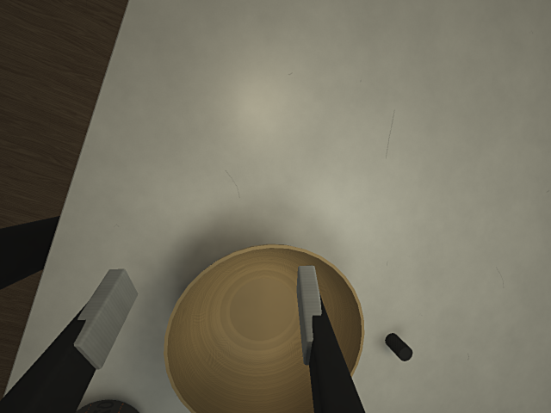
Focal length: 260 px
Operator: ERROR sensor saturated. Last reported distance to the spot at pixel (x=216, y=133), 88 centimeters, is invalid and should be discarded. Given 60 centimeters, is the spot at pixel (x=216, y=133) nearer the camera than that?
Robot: Yep.
